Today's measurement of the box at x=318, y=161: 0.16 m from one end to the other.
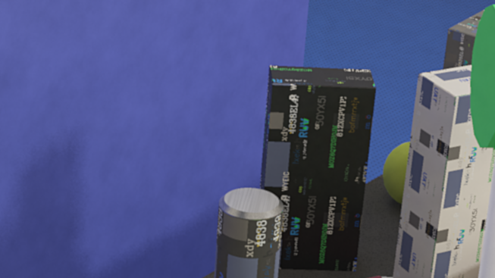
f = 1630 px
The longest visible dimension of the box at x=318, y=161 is 0.16 m.
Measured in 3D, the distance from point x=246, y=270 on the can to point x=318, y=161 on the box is 0.14 m.
